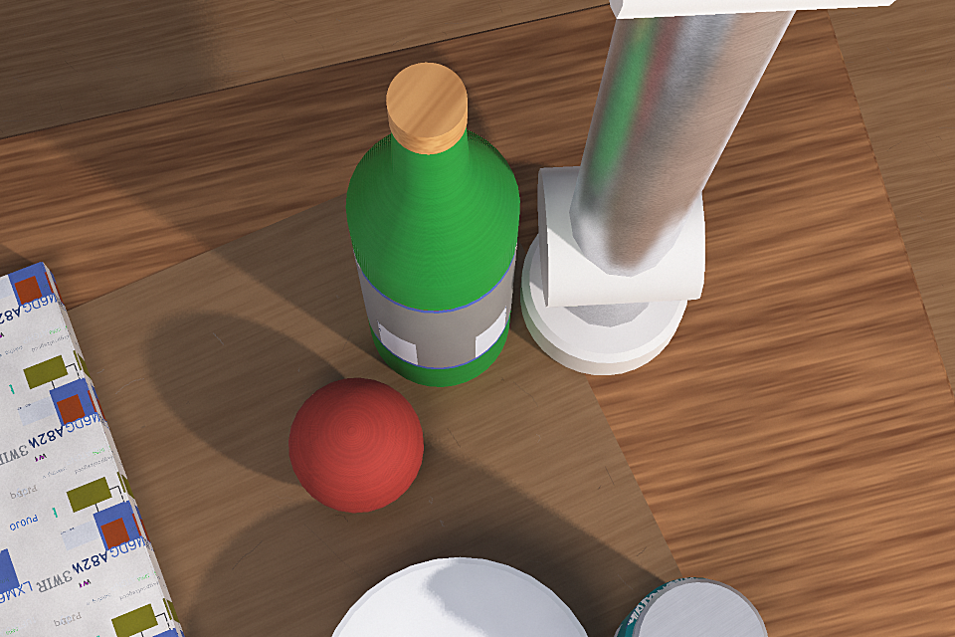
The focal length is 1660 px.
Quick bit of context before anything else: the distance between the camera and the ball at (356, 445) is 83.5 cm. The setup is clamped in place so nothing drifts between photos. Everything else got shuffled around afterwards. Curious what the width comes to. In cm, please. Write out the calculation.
Distance from the camera ≈ 83.5 cm (your figure)
Edges: (288, 444), (423, 444)
Span in the image = 423 − 288 = 135 px
Actual span = distance from the camera × span in the image ÷ focal length = 83.5 × 135 ÷ 1660 = 6.8 cm
